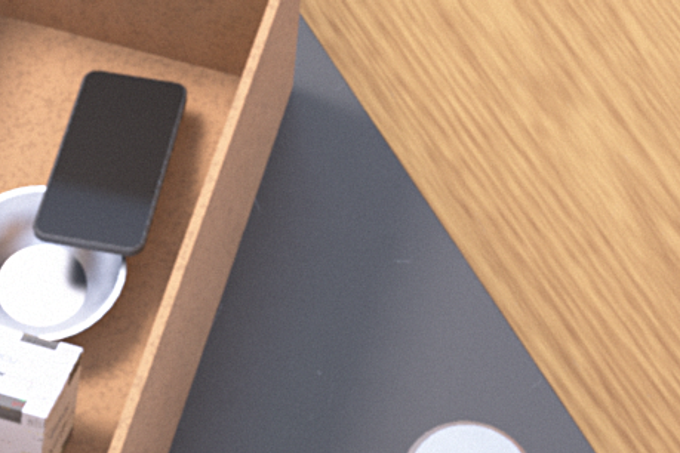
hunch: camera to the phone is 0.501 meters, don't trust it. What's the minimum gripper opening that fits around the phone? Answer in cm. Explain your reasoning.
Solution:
Distance ~ 106.4 cm
Endpoints: (59, 147), (163, 177)
Apparent size = sqrt((163 - 59)**2 + (177 - 147)**2) = 108 px
Focal length ~ 1680 px
Physical size = distance * apparent size / focal length = 106.4 * 108 / 1680 = 6.8 cm
